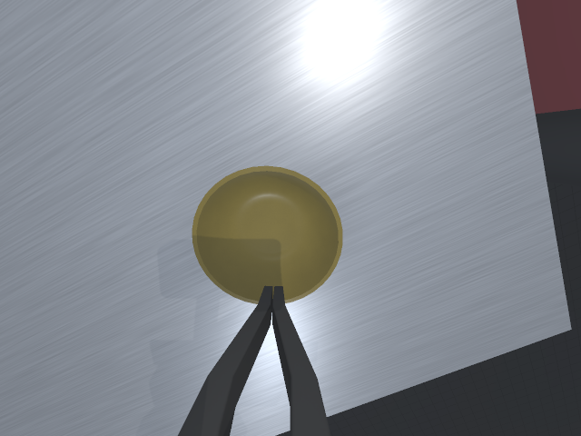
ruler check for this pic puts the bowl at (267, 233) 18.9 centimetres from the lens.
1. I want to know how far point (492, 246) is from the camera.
20 centimetres.
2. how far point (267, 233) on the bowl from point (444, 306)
18 centimetres.
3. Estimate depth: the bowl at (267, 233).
18.9 centimetres.
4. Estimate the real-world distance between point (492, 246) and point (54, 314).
40 centimetres.
